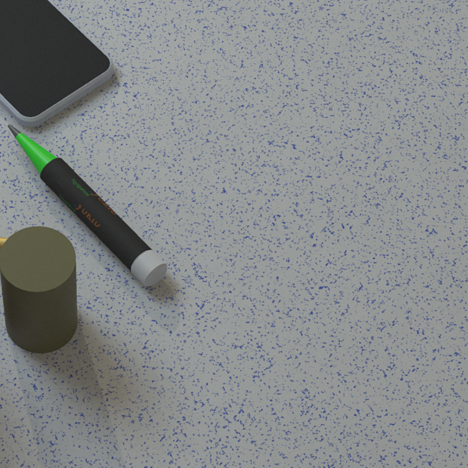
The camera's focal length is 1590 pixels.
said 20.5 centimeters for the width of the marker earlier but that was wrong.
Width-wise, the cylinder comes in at 3.8 centimeters.
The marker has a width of 1.6 centimeters.
